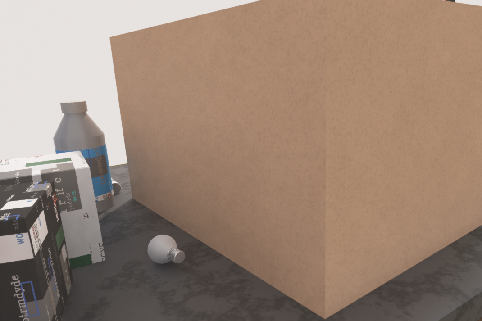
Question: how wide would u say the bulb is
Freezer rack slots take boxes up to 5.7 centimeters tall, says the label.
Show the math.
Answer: Depth ≈ 35.8 cm
Edge pixels: (147, 249), (177, 249)
Size in pixels = 177 − 147 = 30 px
Focal length ≈ 390 px
True size = depth × size in pixels / focal length = 35.8 × 30 / 390 = 2.8 cm
